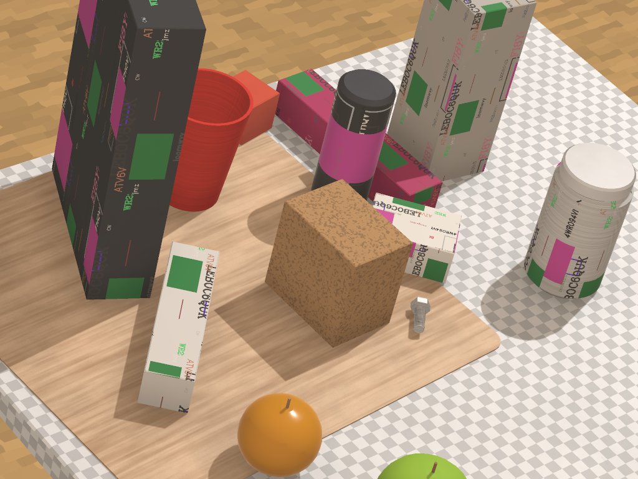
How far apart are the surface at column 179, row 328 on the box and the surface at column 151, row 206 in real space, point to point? 0.1 m
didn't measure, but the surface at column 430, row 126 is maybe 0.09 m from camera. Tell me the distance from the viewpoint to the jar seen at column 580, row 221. 2.15 m
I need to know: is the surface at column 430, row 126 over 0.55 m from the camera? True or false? True
